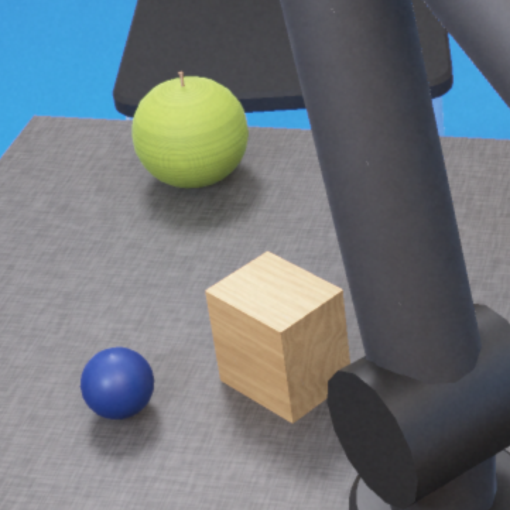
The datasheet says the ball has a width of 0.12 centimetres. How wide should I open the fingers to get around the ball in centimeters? Roughly 3.8 centimetres. The 0.12 centimetres figure must have the wrong number or unit.
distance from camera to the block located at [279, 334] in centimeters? 77.1 centimetres
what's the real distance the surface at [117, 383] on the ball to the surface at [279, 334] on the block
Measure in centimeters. 9.5 centimetres
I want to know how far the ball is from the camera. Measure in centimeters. 78.9 centimetres
